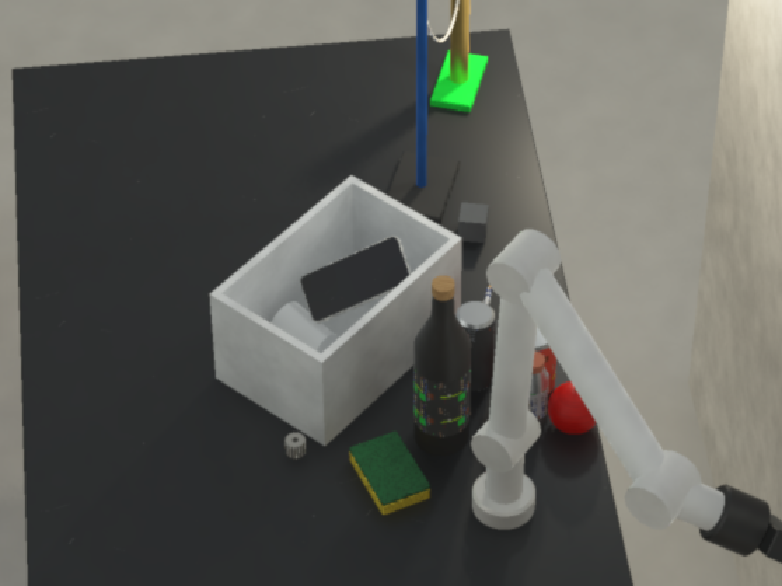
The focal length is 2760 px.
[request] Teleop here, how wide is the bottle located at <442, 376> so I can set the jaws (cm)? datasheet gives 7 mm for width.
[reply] Roughly 7 centimetres. The 7 mm figure must have the wrong number or unit.
